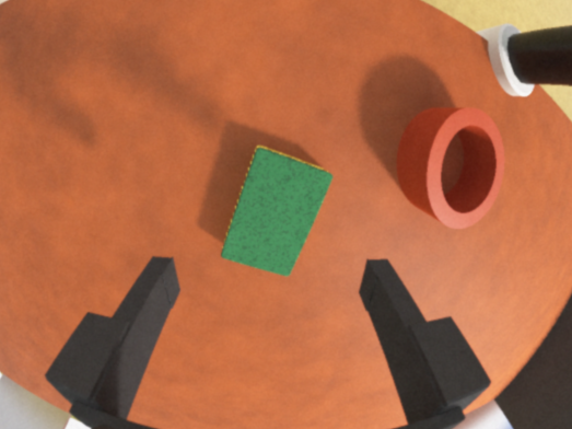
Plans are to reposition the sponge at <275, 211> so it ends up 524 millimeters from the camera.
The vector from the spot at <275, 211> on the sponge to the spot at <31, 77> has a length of 295 millimeters.
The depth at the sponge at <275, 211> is 192 millimeters.
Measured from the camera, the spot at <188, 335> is 260 millimeters away.
